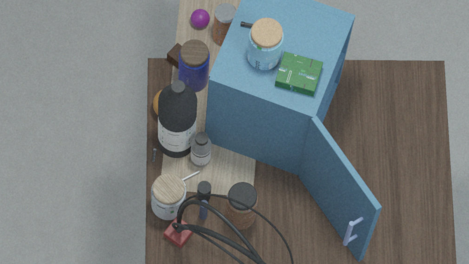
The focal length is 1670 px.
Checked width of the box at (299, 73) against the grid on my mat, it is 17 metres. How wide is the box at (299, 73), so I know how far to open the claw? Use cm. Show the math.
17 metres can't be right, so I'll go by the picture.
Distance ≈ 360.9 cm
Edge pixels: (279, 68), (318, 79)
Size in pixels = sqrt((318 - 279)^2 + (79 - 68)^2) = 41 px
Physical size = distance * size in pixels / focal length = 360.9 * 41 / 1670 = 8.9 cm
